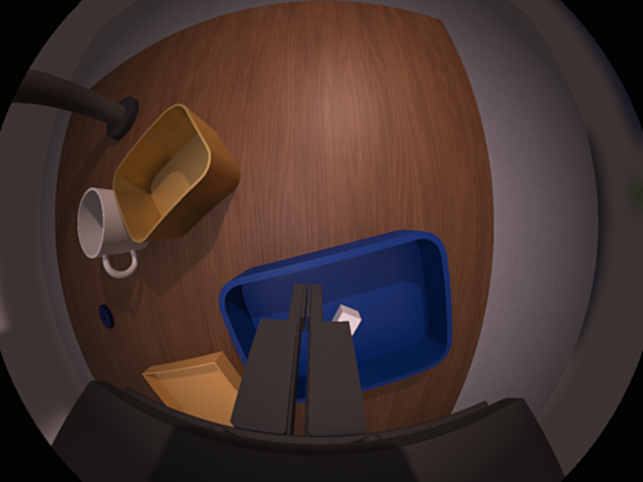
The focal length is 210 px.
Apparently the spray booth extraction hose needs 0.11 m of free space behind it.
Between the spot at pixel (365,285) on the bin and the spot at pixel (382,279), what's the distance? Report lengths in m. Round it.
approximately 0.02 m
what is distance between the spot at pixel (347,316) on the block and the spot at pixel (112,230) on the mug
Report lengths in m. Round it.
approximately 0.31 m
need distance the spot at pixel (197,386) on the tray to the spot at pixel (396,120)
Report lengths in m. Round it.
approximately 0.54 m
